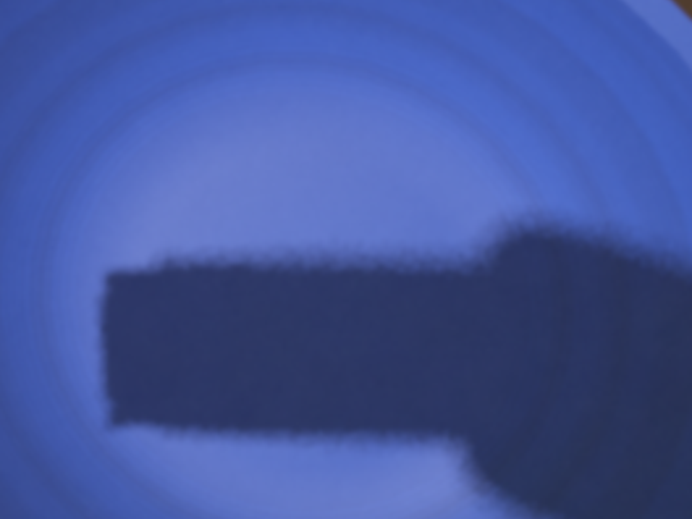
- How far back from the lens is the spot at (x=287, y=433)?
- about 0.151 metres
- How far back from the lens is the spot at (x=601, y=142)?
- about 0.12 metres
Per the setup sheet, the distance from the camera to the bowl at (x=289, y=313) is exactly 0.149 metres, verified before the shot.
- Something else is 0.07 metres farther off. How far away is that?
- 0.219 metres
